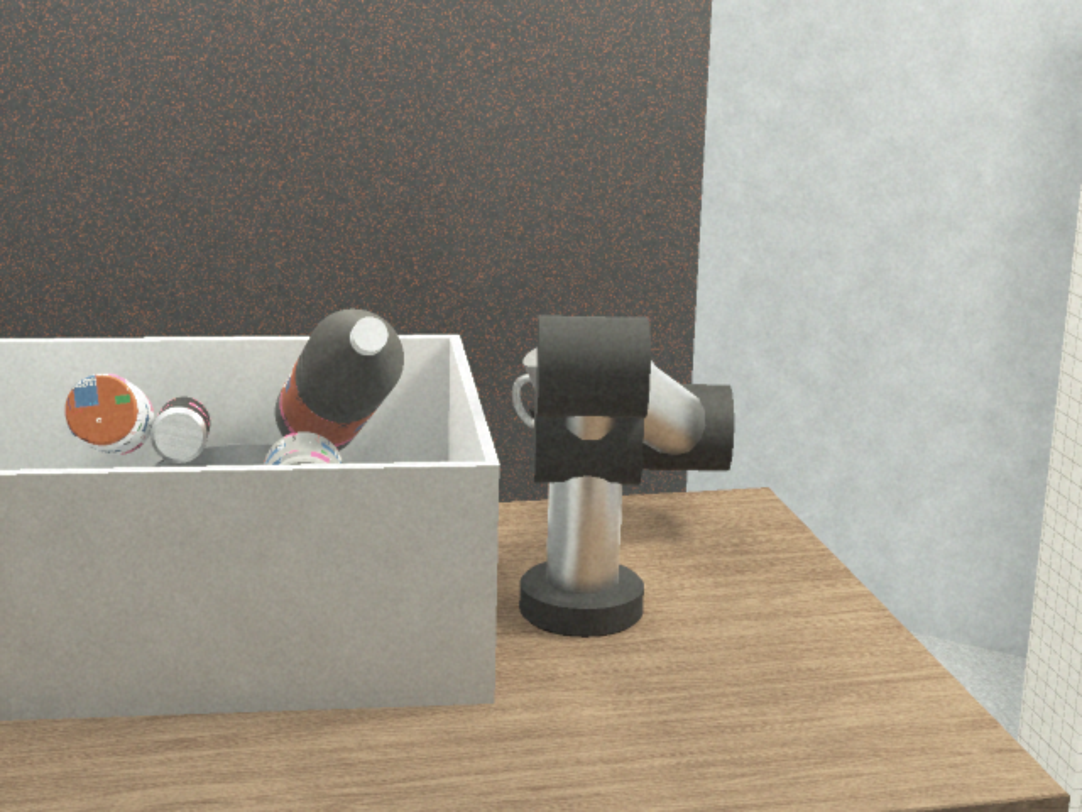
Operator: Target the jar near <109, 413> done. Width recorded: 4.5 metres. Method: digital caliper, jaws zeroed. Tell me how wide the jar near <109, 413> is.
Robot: Roughly 0.09 metres. The 4.5 metres figure must have the wrong number or unit.
